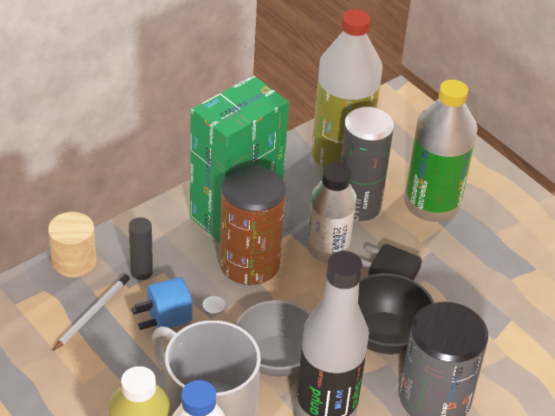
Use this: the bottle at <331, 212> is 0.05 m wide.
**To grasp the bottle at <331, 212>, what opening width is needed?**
0.05 m

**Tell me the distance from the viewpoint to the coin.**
1.52 m

